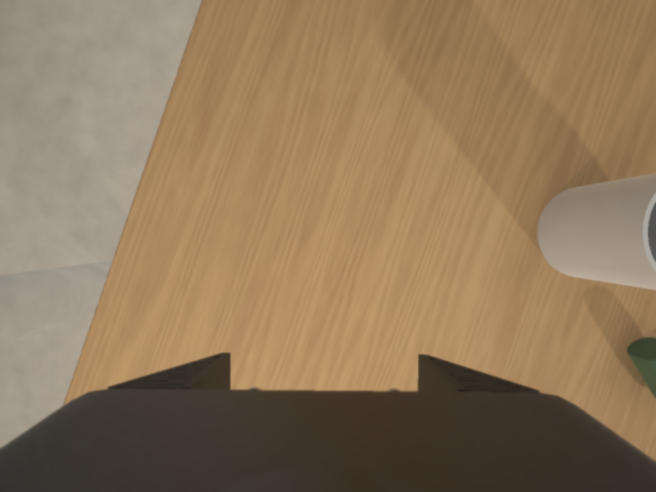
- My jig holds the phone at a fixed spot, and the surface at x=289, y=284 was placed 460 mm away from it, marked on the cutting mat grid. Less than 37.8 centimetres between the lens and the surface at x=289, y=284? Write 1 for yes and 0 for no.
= 0
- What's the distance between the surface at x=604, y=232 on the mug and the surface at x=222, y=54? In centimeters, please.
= 40.5
